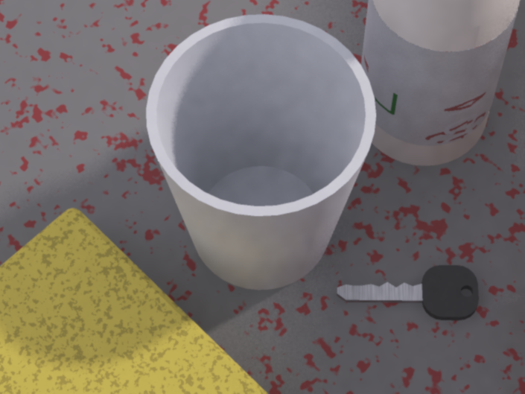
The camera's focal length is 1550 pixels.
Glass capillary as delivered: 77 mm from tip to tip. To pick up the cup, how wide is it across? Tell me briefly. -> Maybe 65 mm.
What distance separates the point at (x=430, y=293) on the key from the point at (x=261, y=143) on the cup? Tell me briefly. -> Somewhere around 75 mm.
